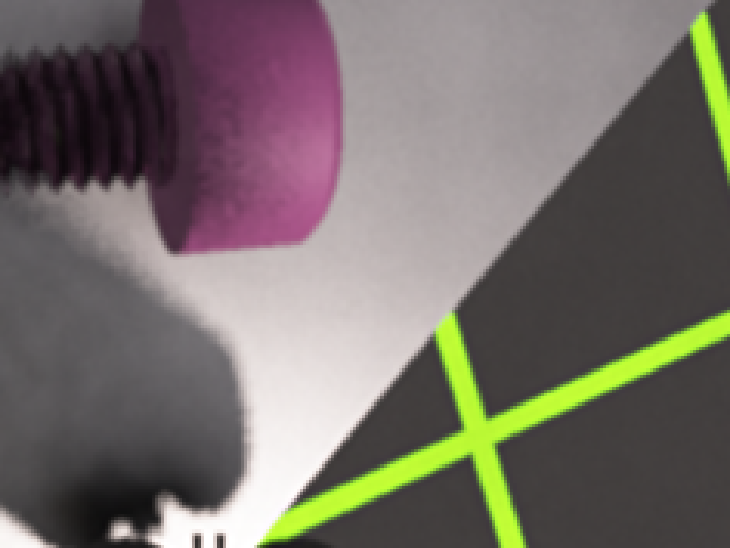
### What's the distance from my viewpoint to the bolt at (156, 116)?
92 mm.

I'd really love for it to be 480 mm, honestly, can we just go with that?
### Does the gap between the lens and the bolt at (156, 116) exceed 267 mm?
Nope.

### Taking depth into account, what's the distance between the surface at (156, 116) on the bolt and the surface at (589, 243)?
72 mm.

